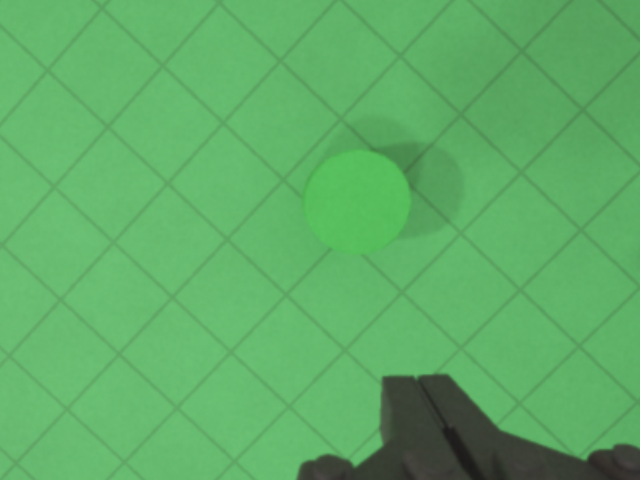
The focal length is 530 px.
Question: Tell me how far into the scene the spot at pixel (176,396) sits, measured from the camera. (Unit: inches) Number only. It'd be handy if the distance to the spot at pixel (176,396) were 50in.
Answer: 8.2

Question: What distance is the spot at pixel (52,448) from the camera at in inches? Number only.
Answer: 8.1

